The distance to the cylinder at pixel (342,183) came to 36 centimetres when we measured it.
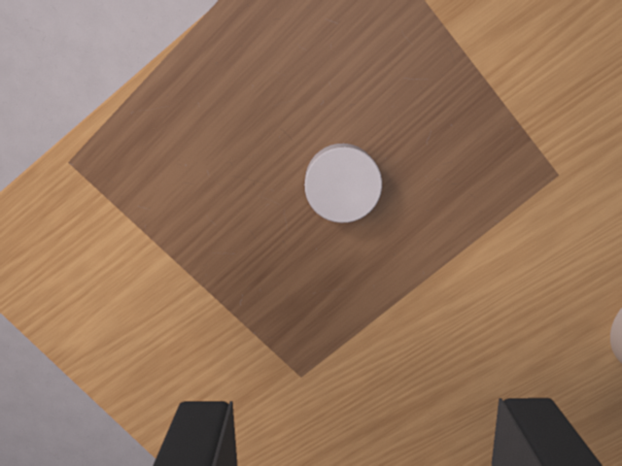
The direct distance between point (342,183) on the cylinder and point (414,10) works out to 13.4 centimetres.
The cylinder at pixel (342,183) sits 36 centimetres from the camera.
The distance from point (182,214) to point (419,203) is 19.5 centimetres.
